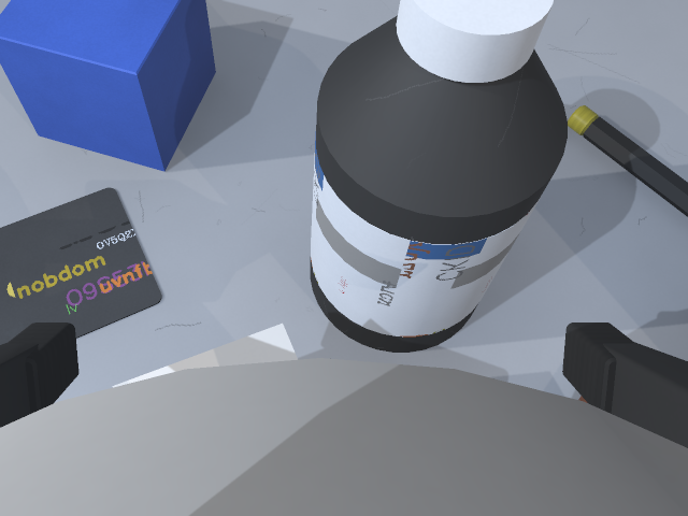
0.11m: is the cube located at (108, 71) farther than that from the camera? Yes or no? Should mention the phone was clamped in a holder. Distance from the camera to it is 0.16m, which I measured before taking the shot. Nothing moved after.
Yes.
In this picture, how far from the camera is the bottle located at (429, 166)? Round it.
0.11m.
